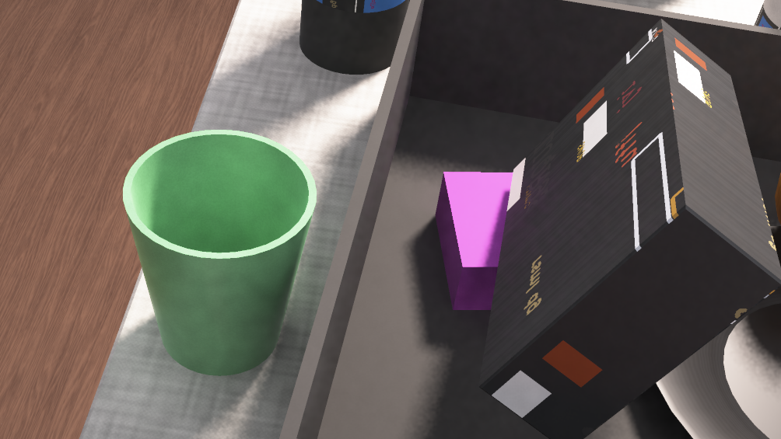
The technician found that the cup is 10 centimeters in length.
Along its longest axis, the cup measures 10 centimeters.
